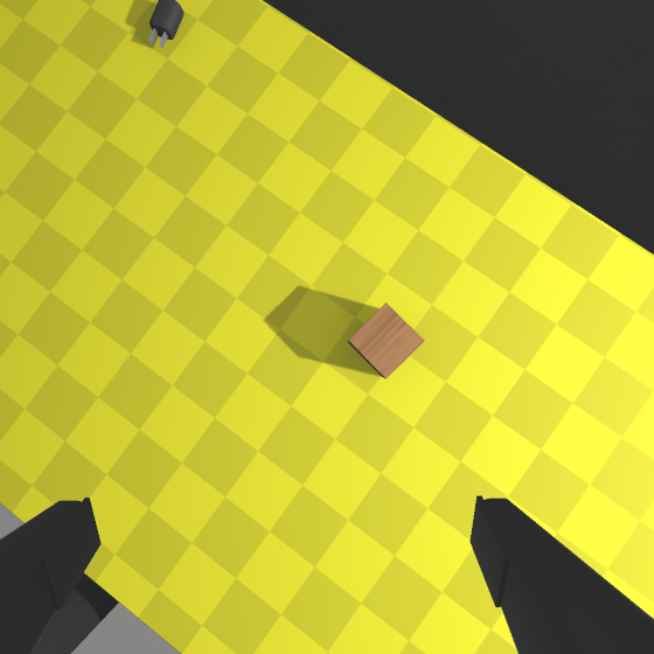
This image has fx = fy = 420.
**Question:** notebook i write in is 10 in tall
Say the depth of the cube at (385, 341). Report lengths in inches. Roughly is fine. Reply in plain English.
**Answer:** The cube at (385, 341) is at a depth of 15 in.

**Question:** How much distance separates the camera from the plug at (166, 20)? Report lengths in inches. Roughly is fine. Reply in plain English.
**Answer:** Seen from the camera, the plug at (166, 20) lies at a depth of 18 in.

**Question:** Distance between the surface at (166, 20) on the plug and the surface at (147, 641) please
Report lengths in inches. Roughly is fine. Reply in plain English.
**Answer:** A string stretched from the surface at (166, 20) on the plug to the surface at (147, 641) would measure 61 in.

